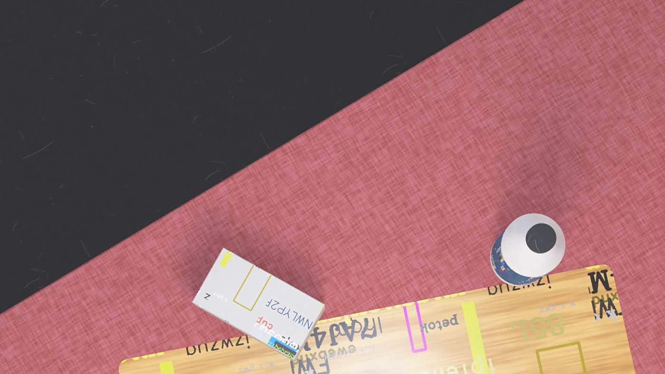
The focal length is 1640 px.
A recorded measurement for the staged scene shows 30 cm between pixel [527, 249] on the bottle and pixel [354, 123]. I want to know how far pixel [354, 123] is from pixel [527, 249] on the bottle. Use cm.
It comes to 30 cm.
